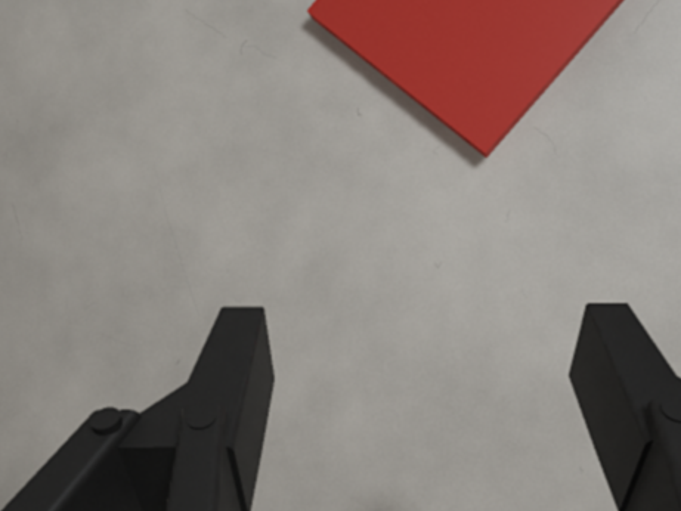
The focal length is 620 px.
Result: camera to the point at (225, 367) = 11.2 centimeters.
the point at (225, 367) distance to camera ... 11.2 centimeters
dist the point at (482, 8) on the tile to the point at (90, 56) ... 18.6 centimeters
